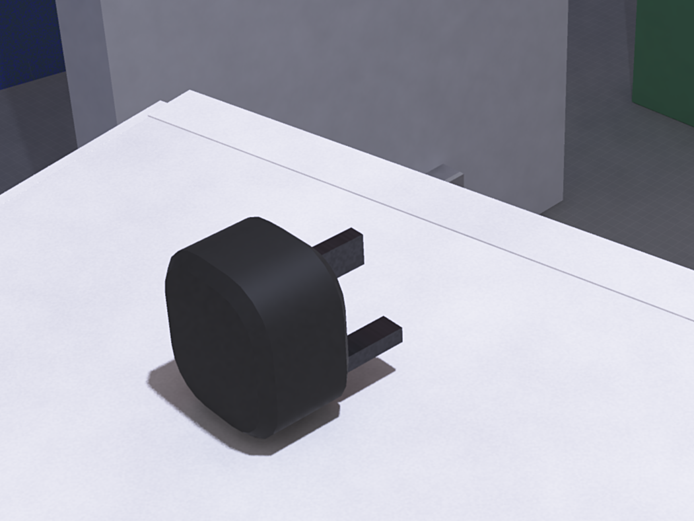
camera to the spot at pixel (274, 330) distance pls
around 14 in
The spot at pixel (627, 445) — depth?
around 14.6 in
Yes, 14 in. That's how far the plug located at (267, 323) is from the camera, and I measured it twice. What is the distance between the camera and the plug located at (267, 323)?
14 in
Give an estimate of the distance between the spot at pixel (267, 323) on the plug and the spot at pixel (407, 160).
around 89.2 in
